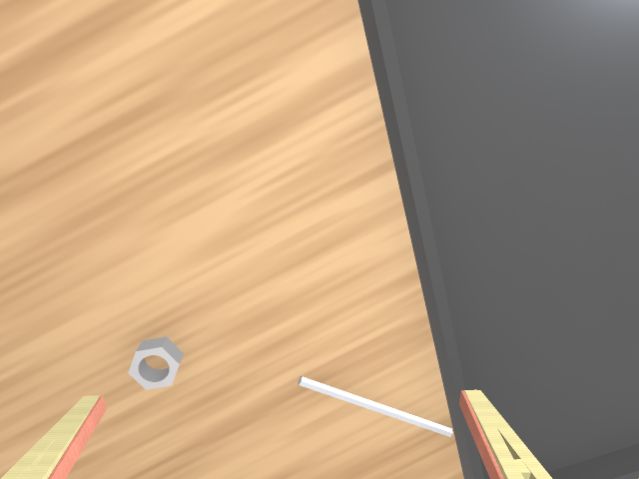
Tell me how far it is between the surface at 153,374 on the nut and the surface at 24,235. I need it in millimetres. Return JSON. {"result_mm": 54}
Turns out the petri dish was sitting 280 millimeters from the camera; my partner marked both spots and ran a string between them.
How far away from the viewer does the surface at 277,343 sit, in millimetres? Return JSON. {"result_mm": 138}
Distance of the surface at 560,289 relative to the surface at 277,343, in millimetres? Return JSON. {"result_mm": 92}
